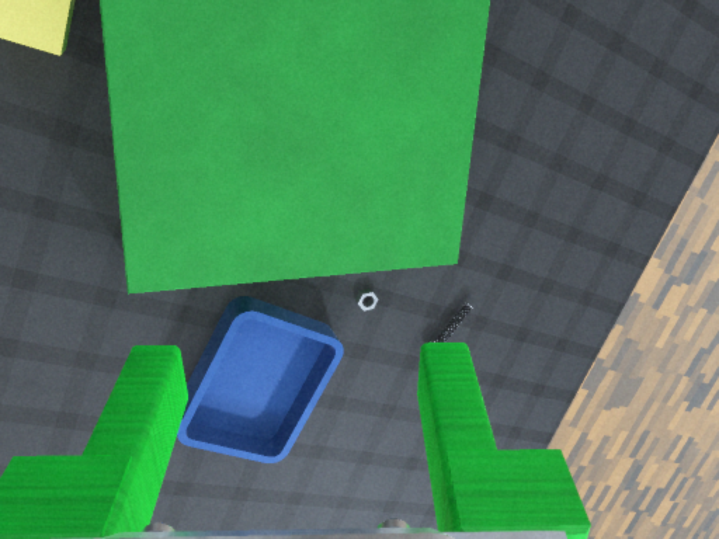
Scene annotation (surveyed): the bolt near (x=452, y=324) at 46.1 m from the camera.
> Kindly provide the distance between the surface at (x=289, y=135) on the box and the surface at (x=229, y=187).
4 centimeters
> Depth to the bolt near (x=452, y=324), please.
That 46.1 m doesn't fit this picture. I'd estimate 46.1 centimeters.
